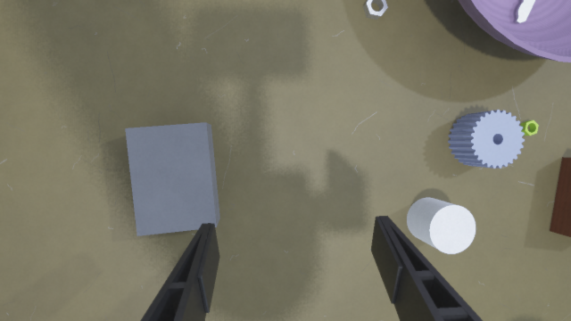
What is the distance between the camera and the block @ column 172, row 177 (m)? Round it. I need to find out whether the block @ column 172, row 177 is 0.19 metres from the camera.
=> 0.18 metres
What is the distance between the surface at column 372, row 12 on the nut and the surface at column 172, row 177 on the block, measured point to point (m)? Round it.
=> 0.16 metres
